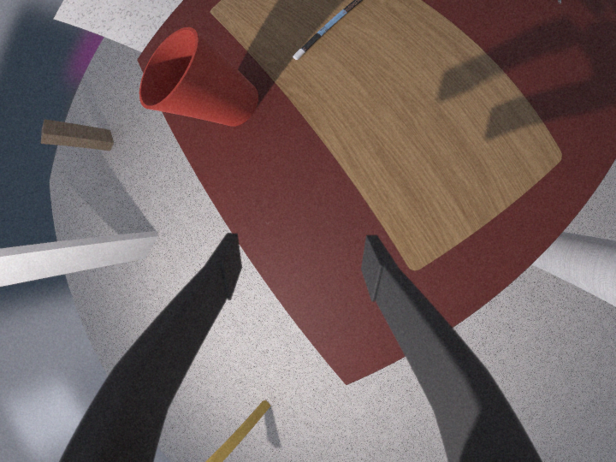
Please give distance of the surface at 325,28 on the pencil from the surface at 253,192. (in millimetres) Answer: 203
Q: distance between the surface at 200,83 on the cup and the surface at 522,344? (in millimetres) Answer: 1333
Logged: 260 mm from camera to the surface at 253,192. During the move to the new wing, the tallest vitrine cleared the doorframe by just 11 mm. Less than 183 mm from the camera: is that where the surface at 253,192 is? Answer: no
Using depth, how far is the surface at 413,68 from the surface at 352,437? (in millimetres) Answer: 1606
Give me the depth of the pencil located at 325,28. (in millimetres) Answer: 208
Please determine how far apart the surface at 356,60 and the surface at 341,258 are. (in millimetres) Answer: 203
